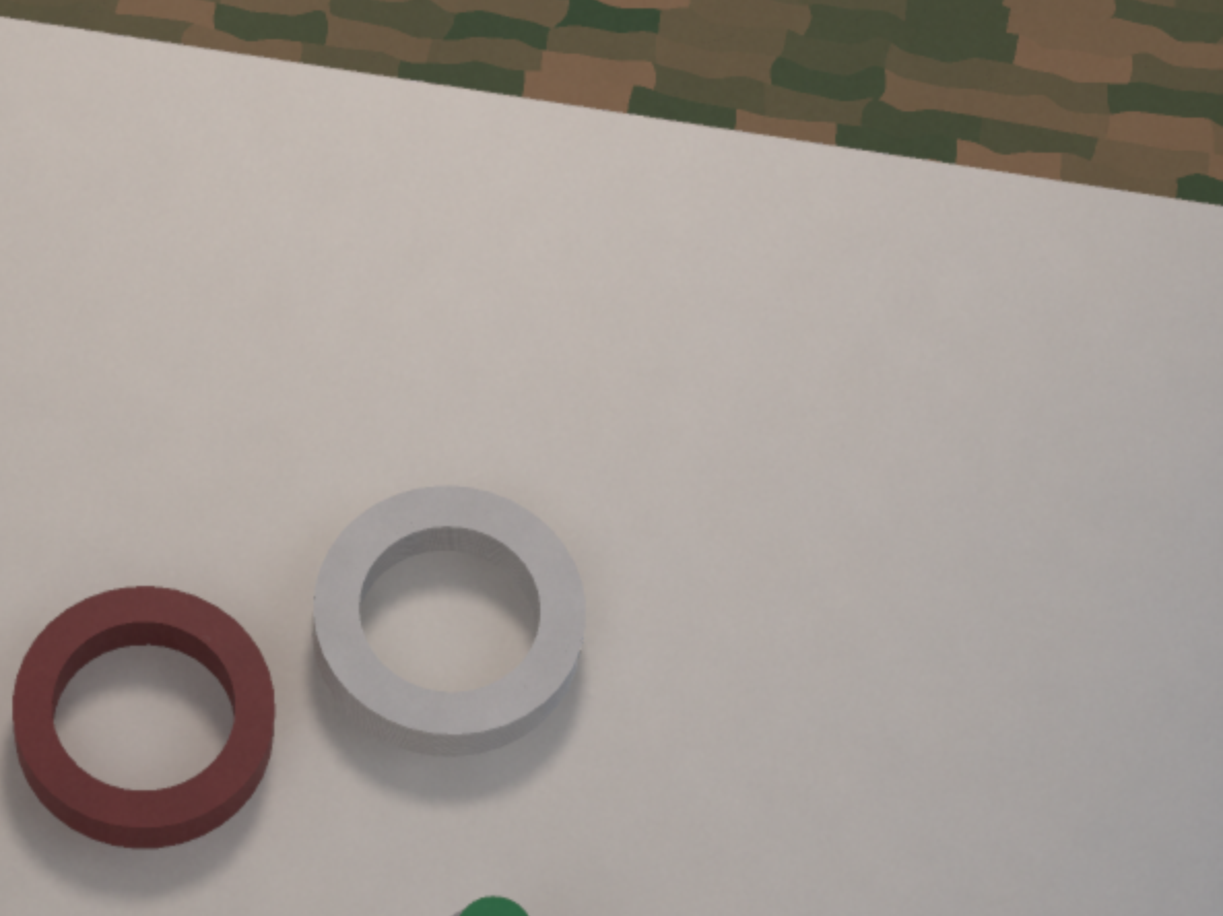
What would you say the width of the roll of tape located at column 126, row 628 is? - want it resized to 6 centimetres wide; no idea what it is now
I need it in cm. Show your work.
Depth ≈ 186.1 cm
Edge pixels: (13, 717), (273, 717)
Size in the image = 273 − 13 = 260 px
Focal length ≈ 4510 px
True size = depth × size in the image ÷ focal length = 186.1 × 260 ÷ 4510 = 10.7 cm
